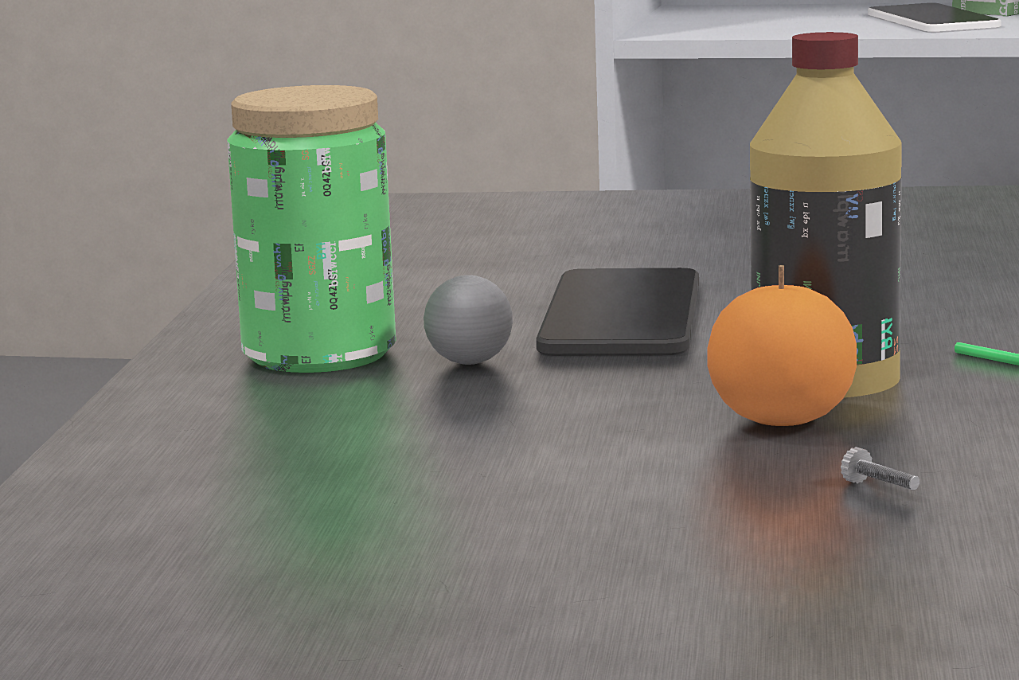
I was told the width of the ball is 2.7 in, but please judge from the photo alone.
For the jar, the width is 3 in.
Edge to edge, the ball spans 1.7 in.
